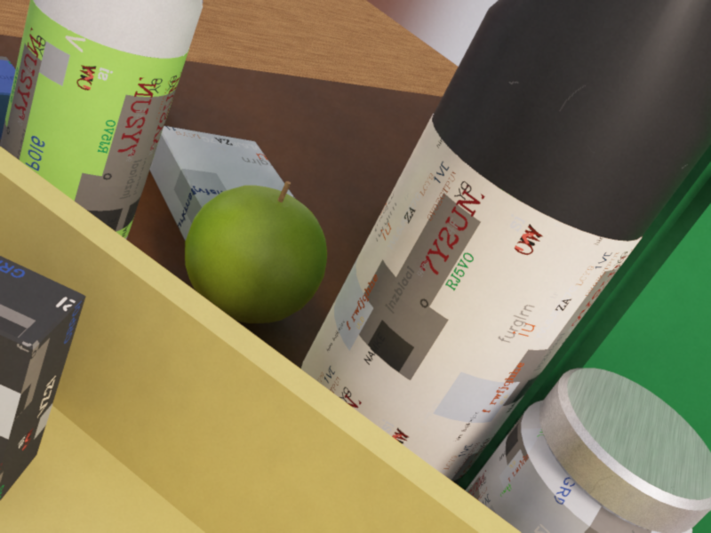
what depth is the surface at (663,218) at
I'd say 25.3 cm.
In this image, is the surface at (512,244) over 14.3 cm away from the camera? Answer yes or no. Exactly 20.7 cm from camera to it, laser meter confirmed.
yes
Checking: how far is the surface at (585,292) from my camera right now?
Depth: 22.1 cm.
